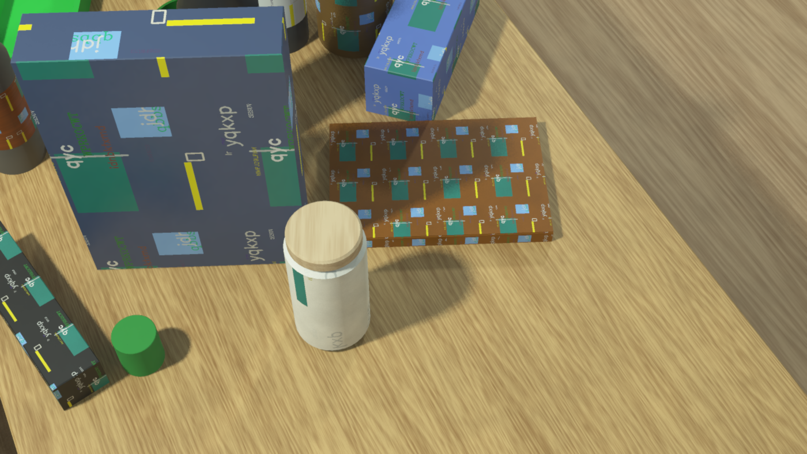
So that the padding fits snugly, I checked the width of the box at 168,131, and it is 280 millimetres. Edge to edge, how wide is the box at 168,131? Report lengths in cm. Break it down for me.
Actual size ~ 28.0 cm (from the question)
No estimate is needed, so the answer is 28.0 cm.
